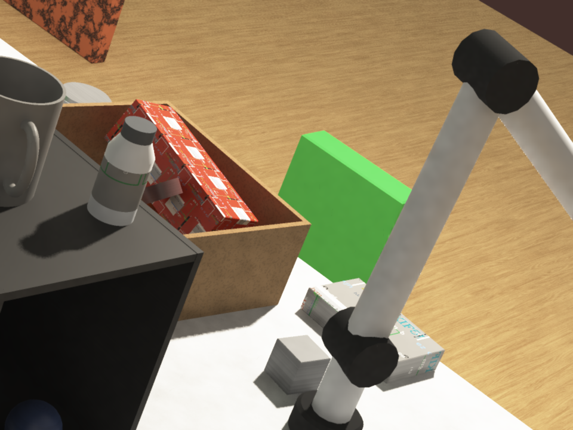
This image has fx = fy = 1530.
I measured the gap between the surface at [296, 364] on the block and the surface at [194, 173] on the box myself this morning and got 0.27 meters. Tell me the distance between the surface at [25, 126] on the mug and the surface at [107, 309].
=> 0.25 meters
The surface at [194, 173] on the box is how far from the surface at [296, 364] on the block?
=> 0.27 meters
